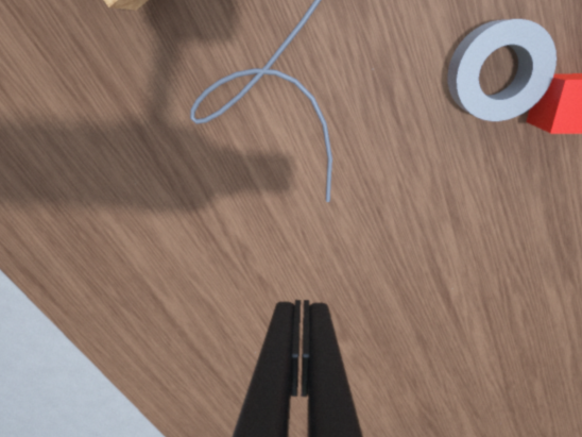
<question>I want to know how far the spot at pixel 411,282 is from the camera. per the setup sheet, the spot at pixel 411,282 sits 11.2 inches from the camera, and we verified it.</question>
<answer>11.2 inches</answer>
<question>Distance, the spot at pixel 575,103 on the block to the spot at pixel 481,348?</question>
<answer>Around 8.1 inches</answer>
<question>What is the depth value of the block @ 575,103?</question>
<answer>Around 7.6 inches</answer>
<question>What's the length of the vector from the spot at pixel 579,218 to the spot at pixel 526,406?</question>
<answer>Around 7.7 inches</answer>
